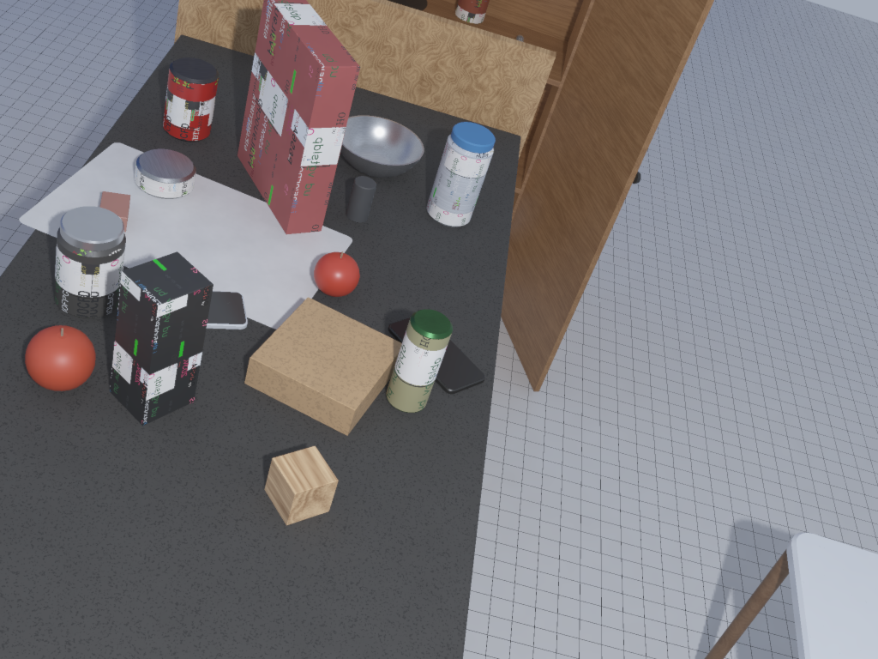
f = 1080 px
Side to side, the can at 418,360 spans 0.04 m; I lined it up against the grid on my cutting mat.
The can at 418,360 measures 0.04 m across.
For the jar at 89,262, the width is 0.06 m.
